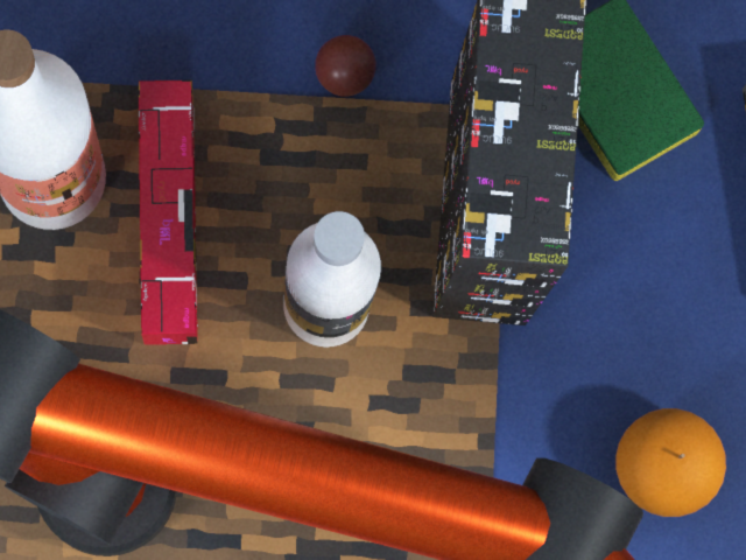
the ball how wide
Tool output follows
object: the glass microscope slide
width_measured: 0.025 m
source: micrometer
0.04 m

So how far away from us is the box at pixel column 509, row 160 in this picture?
1.36 m

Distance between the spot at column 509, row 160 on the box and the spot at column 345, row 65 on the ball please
0.23 m

